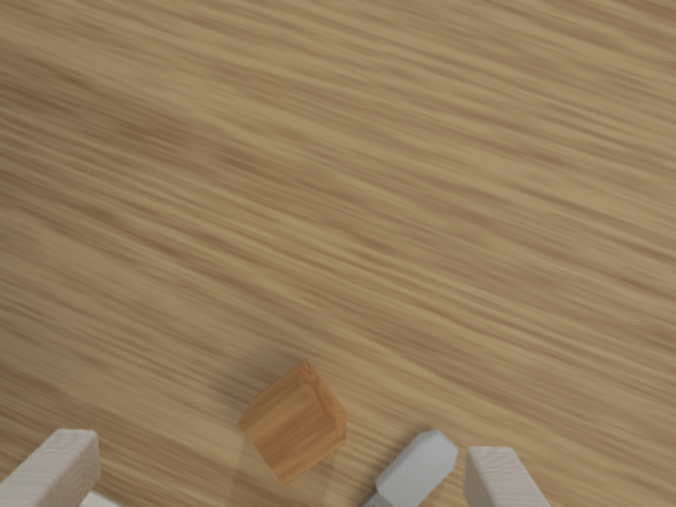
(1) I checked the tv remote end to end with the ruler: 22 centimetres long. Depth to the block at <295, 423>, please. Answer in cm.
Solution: 14.5 centimetres
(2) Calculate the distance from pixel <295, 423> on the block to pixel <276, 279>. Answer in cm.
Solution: 5.2 centimetres
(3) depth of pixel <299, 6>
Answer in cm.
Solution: 16.3 centimetres
